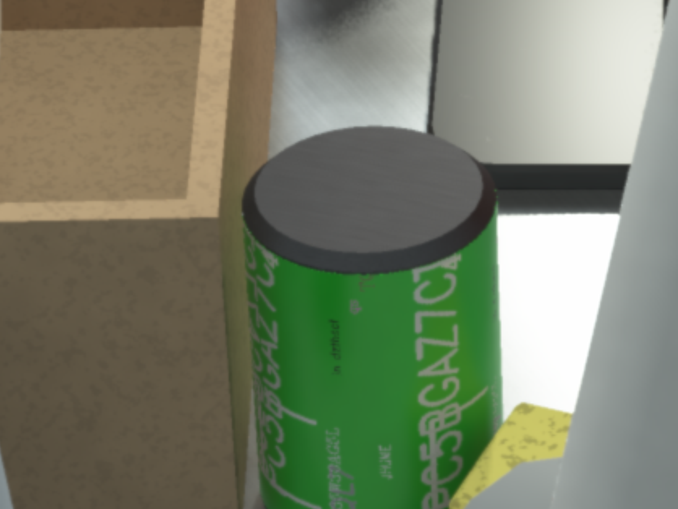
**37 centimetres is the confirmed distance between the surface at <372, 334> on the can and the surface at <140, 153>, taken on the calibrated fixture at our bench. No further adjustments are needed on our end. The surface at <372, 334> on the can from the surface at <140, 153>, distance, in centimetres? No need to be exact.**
It's 37 centimetres, as stated.

